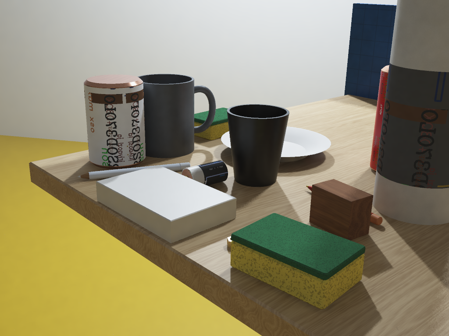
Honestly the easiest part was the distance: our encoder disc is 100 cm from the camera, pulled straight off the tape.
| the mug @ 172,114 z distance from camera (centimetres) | 69.9 |
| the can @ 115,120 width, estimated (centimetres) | 7.2 |
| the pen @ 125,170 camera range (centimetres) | 64.5 |
